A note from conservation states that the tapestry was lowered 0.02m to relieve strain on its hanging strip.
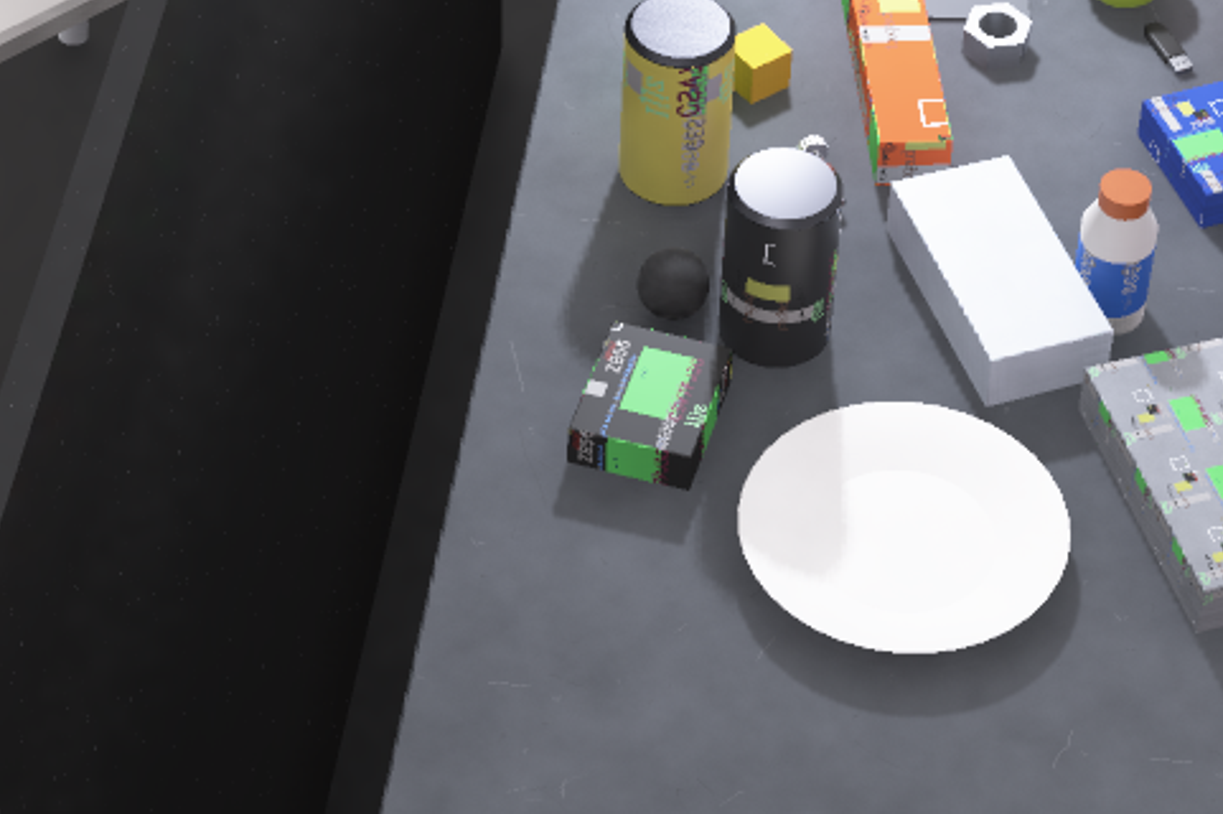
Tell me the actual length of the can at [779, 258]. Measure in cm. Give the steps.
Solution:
Distance ≈ 244.4 cm
Endpoints: (769, 367), (789, 149)
Apparent size = sqrt((789 - 769)^2 + (367 - 149)^2) = 219 px
Focal length ≈ 4240 px
Physical size = distance * apparent size / focal length = 244.4 * 219 / 4240 = 12.6 cm
